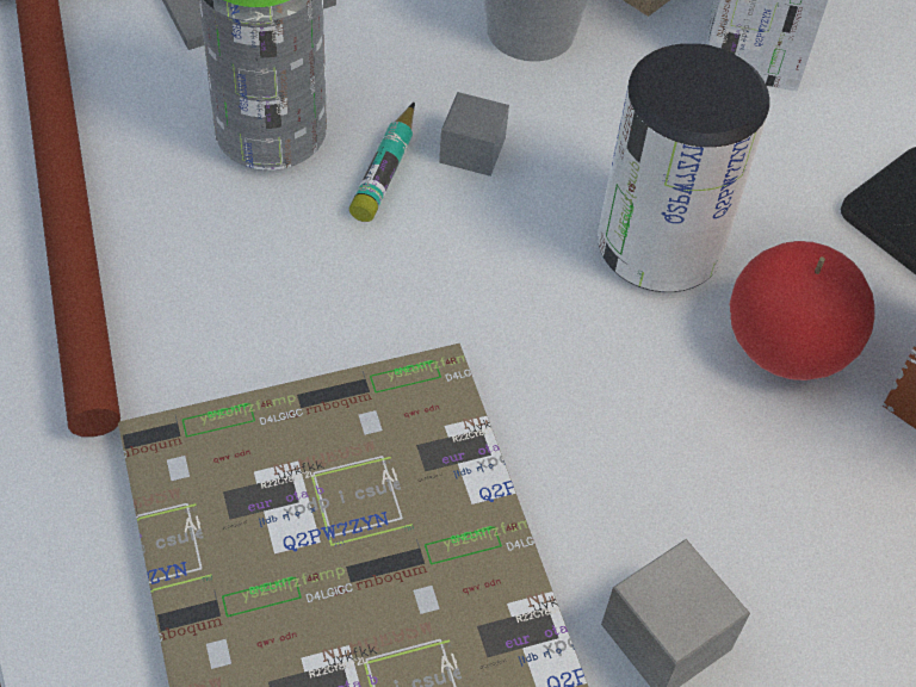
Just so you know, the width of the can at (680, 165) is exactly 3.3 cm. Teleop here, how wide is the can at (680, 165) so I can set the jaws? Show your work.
True span ≈ 3.3 cm (as stated)
Answer: 3.3 cm
